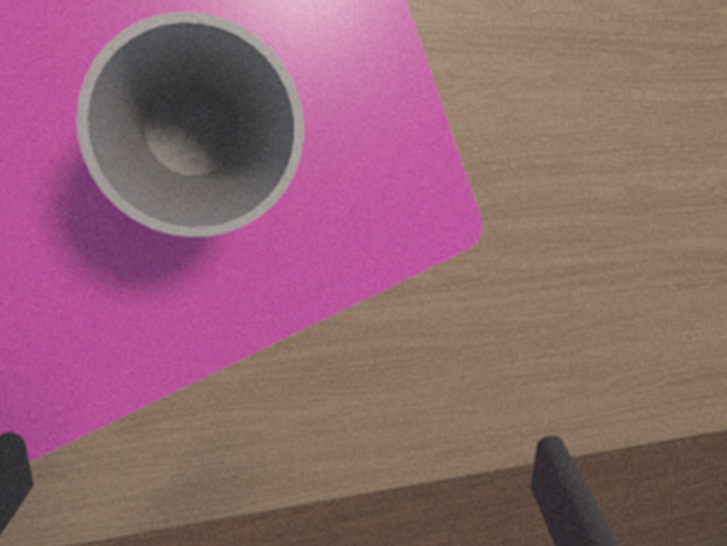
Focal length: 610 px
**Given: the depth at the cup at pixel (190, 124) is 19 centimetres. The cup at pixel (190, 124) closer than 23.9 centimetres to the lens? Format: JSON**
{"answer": true}

